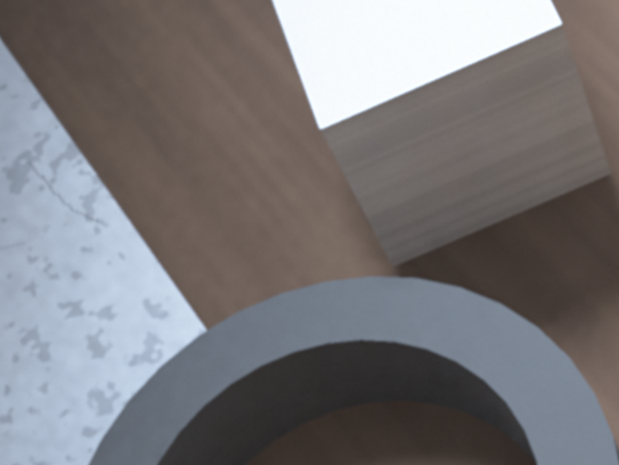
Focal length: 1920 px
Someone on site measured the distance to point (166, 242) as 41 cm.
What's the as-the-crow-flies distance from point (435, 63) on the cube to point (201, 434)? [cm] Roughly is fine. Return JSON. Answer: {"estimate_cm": 8}
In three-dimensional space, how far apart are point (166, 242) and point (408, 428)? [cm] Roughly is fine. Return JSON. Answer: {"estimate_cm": 8}
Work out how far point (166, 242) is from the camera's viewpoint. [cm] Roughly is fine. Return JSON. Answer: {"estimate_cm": 41}
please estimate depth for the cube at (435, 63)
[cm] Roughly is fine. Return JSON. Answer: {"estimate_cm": 35}
